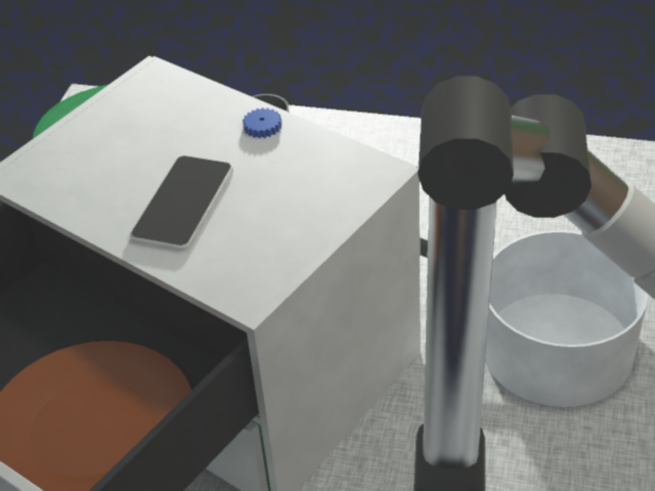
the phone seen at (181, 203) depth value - 1.31 m.
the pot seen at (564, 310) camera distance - 1.59 m.
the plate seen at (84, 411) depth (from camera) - 1.3 m.
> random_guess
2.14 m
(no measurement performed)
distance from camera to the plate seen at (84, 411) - 1.3 m.
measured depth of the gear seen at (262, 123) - 1.4 m.
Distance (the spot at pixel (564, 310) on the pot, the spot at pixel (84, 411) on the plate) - 0.65 m.
